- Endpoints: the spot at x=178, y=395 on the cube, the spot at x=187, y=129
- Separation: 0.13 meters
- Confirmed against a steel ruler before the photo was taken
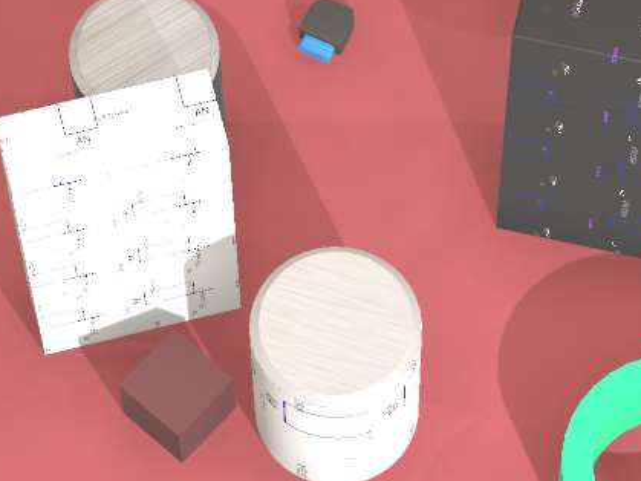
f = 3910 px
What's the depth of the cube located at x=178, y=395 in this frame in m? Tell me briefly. 1.39 meters.
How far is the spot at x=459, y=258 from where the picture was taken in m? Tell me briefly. 1.45 meters from the camera.
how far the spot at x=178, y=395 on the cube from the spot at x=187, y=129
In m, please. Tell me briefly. 0.13 meters, as you mentioned.
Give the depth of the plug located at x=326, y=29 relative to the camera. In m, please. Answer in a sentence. The depth is 1.47 meters.
